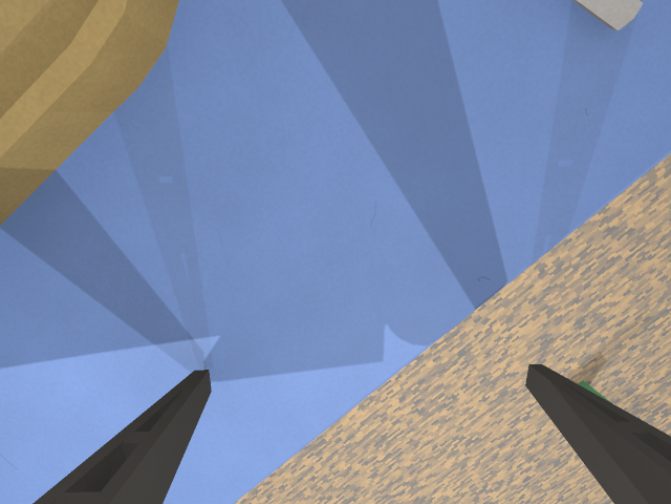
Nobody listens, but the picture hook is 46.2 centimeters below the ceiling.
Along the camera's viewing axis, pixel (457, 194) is 7.3 centimeters out.
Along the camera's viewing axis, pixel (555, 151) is 7.2 centimeters out.
